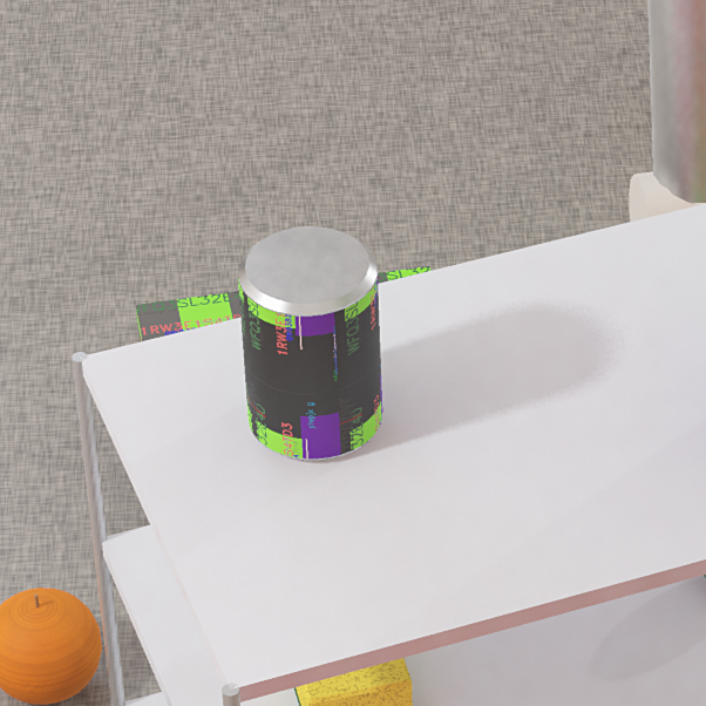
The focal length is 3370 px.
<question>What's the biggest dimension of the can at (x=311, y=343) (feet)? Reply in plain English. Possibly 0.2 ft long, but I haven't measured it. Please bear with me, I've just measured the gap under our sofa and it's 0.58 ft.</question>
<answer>That's around 0.4 ft.</answer>
